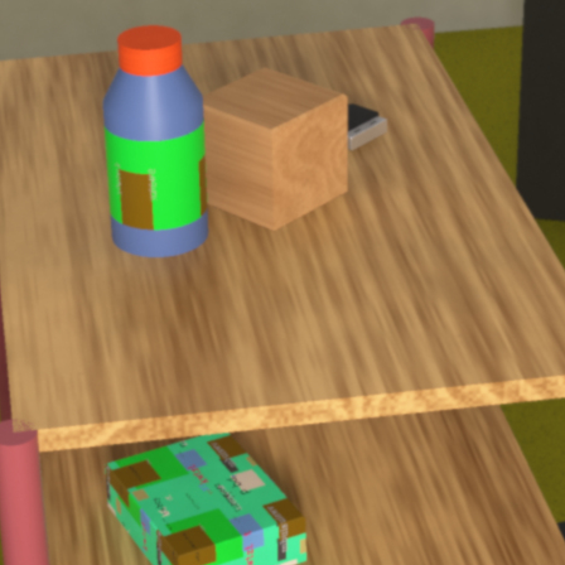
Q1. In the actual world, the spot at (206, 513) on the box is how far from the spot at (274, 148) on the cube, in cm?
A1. 18 centimetres

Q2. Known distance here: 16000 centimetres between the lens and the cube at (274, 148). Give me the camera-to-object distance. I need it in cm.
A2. It looks closer to 97.5 centimetres, so I'd double-check that 16000 centimetres.

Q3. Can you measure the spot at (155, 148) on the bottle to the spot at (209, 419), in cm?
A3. 15.3 centimetres

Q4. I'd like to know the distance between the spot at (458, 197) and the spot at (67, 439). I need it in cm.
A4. 27.2 centimetres

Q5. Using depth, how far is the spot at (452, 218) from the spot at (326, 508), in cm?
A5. 16.1 centimetres

